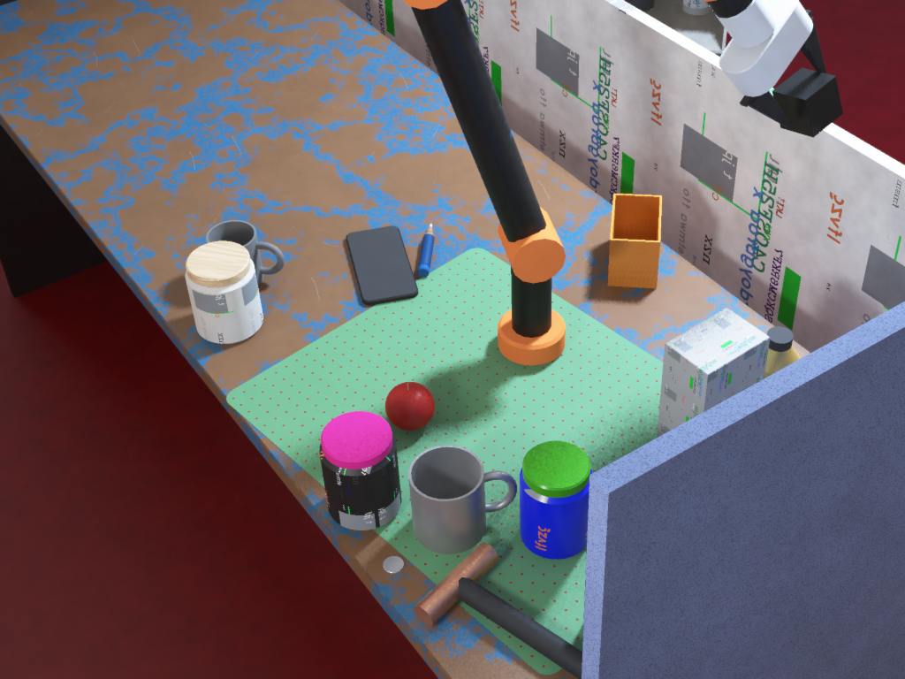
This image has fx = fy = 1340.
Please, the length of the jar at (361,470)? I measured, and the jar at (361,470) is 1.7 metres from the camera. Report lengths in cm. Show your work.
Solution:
Depth = 170.0 cm, as given
Opposite edges: (352, 412), (370, 528)
Apparent size = sqrt((370 - 352)^2 + (528 - 412)^2) = 117 px
Actual size = depth * apparent size / focal length = 170.0 * 117 / 1340 = 14.8 cm
